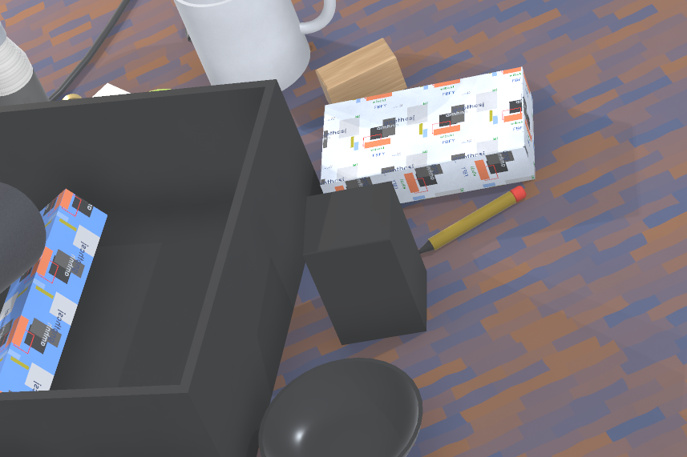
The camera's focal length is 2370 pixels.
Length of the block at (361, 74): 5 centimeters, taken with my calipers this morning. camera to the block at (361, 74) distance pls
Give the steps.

True size ≈ 5.0 cm (given)
Edge pixels: (324, 91), (397, 62)
Size in the image = √((397 - 324)² + (91 - 62)²) = 79 px
Distance = focal length · true size / size in the image = 2370 · 5.0 / 79 = 150.0 cm
